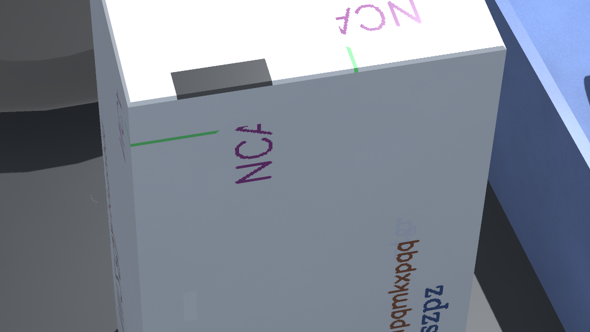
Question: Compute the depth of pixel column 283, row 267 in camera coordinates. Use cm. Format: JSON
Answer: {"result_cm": 49.9}

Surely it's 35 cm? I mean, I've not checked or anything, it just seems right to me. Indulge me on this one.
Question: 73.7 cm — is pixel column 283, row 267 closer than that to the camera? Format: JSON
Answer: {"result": true}

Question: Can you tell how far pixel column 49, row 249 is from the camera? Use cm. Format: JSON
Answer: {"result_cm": 63.5}

